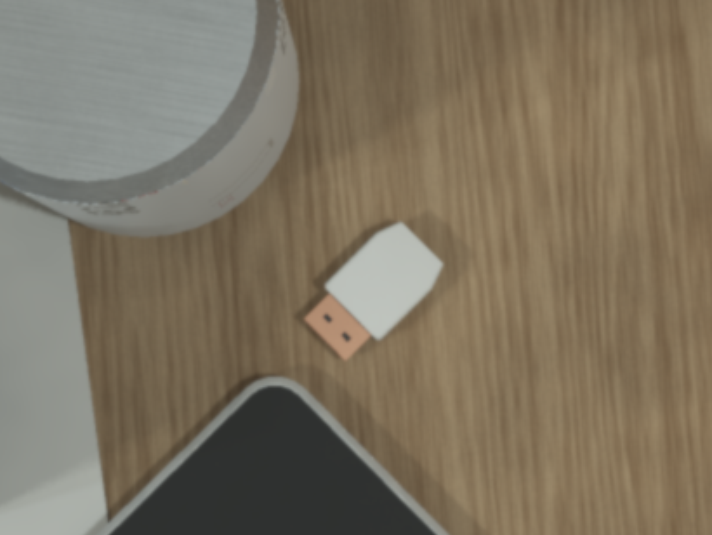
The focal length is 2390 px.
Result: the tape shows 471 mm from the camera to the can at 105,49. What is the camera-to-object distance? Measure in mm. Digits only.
471
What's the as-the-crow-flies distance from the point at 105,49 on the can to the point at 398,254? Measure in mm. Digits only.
122
